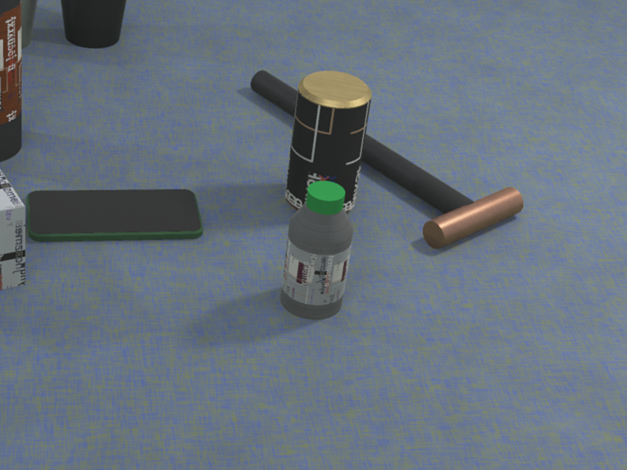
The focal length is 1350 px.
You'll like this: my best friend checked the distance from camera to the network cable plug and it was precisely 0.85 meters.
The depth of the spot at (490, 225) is 1.254 meters.
